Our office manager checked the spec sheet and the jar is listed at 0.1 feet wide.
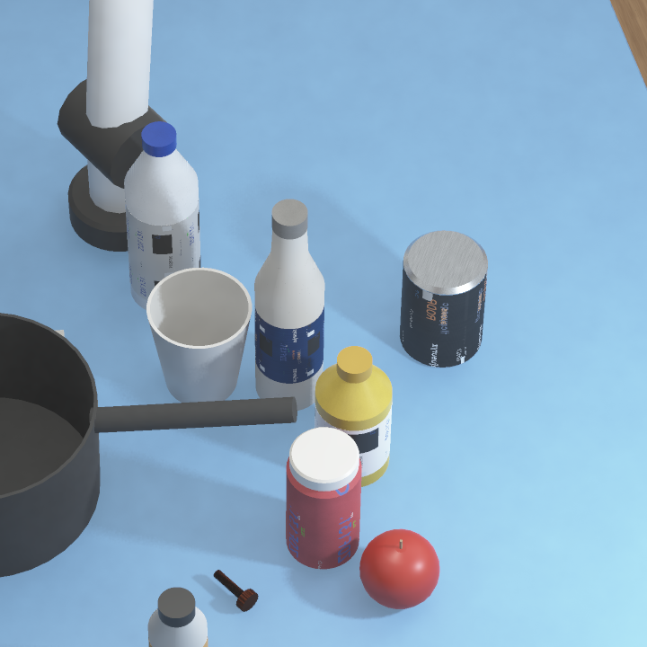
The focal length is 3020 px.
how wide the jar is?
0.1 feet
